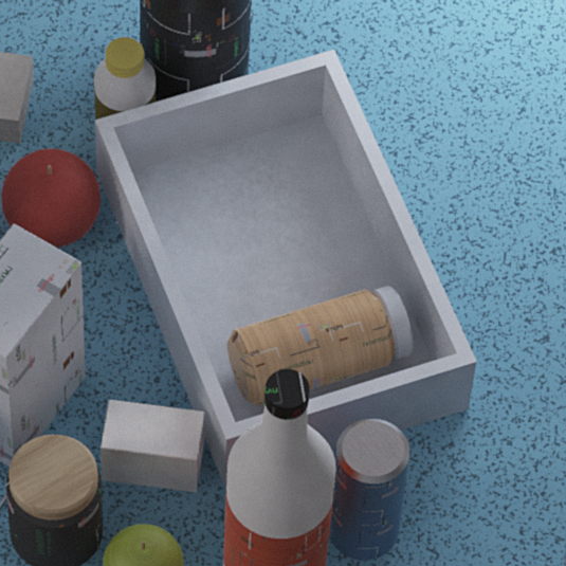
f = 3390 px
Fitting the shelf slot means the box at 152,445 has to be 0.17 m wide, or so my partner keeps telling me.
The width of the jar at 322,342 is 0.06 m.
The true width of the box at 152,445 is 0.07 m.
